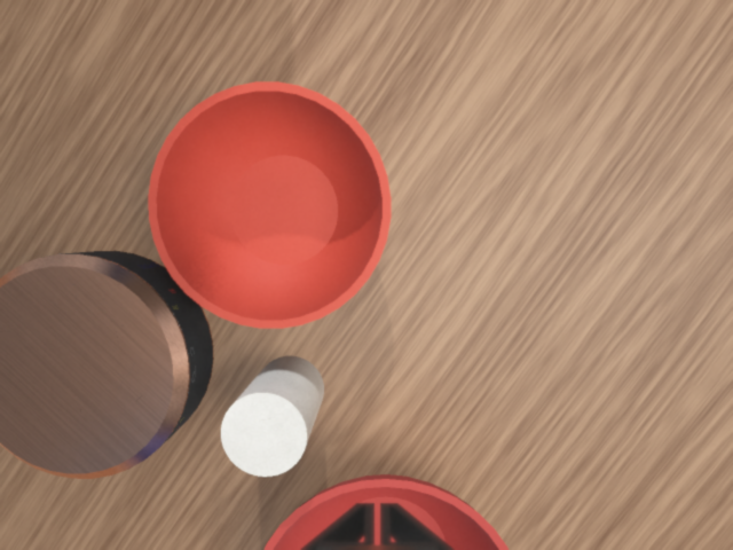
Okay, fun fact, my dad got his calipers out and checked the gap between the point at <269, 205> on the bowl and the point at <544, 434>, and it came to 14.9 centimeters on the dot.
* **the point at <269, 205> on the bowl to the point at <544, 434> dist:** 14.9 centimeters
